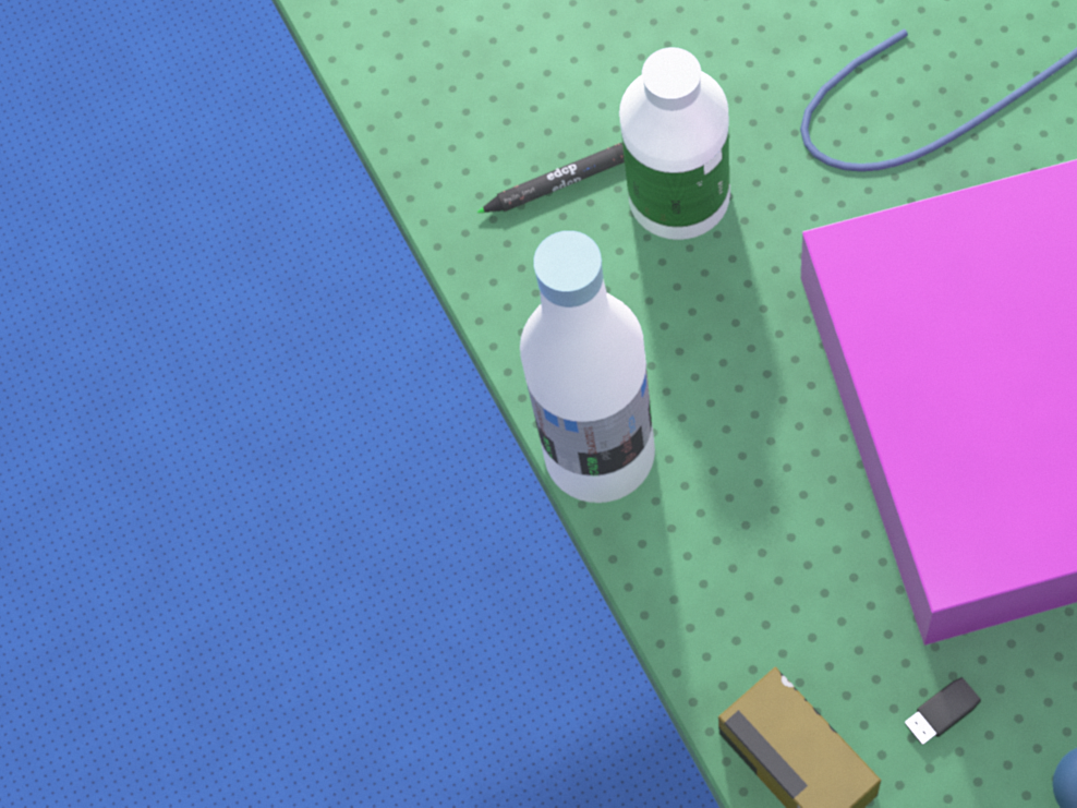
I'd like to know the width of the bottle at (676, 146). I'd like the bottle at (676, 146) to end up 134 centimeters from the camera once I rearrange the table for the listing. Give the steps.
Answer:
Depth ≈ 118.1 cm
Endpoints: (623, 146), (728, 140)
Size in pixels = √((728 - 623)² + (146 - 140)²) = 105 px
Focal length ≈ 2230 px
Real size = depth × size in pixels / focal length = 118.1 × 105 / 2230 = 5.6 cm
